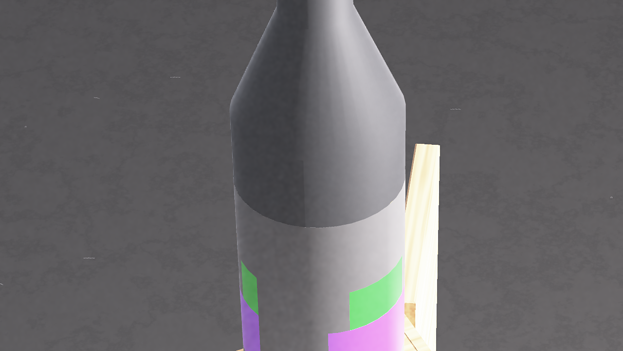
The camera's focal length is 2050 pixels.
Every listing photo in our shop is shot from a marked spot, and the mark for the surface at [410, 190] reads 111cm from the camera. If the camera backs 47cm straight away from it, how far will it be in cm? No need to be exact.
Going by the figure you gave, it's 158cm.
